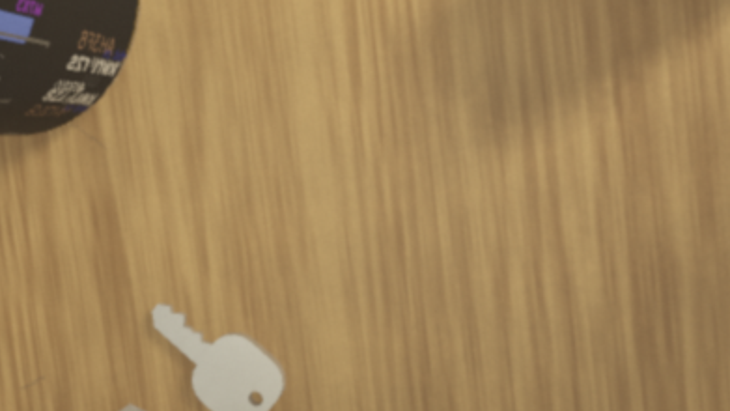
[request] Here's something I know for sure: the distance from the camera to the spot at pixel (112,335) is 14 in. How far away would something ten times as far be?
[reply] 140 in
